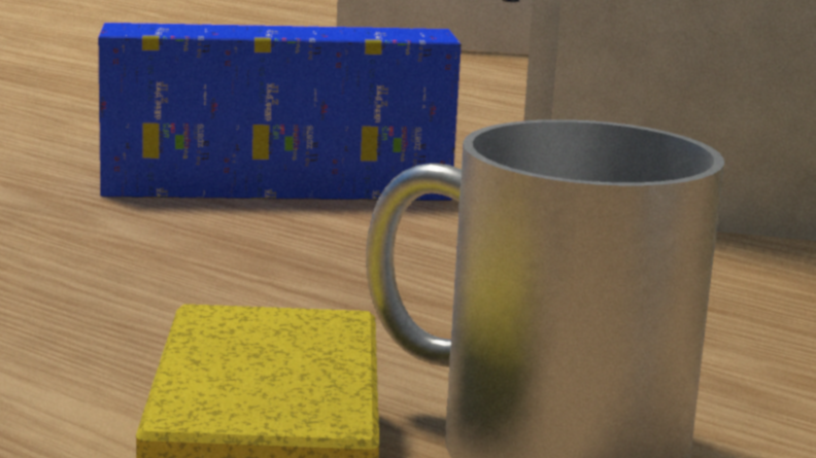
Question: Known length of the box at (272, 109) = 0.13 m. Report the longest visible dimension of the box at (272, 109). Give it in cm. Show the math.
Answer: Physical span: about 13.0 cm (as stated)
Answer: 13.0 cm
